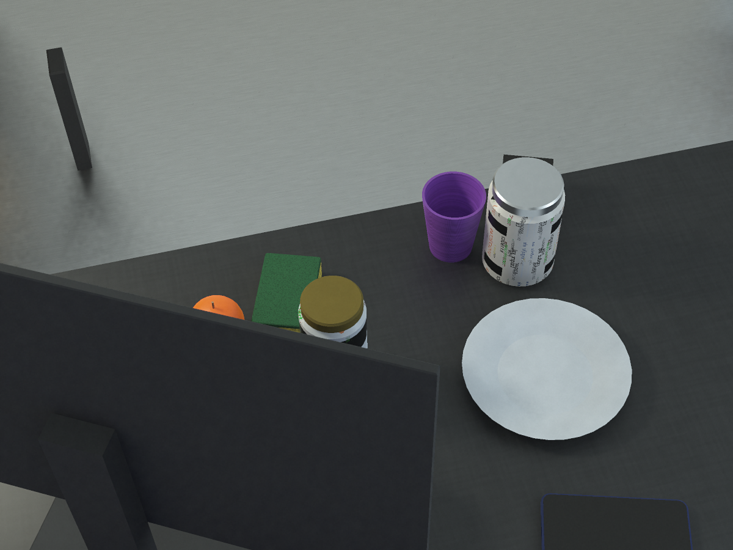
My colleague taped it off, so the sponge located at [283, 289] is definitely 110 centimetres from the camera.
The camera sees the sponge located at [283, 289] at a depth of 110 centimetres.
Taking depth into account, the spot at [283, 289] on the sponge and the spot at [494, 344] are 20 centimetres apart.
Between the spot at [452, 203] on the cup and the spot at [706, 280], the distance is 25 centimetres.
